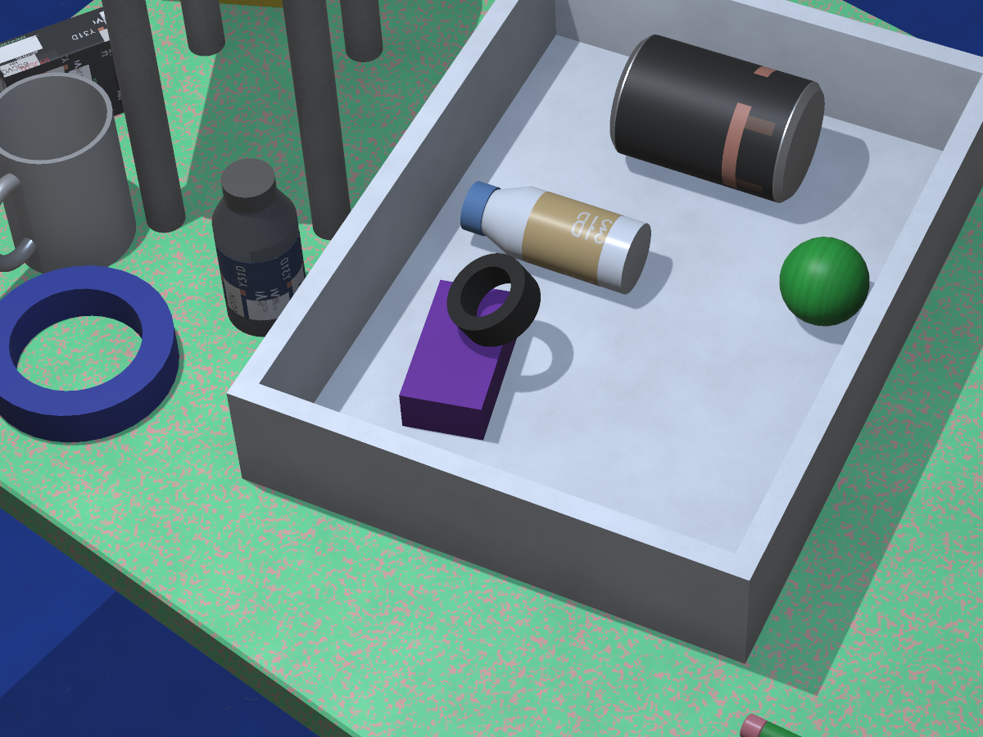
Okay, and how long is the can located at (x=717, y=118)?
approximately 0.4 ft
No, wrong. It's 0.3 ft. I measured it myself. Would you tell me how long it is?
0.3 ft
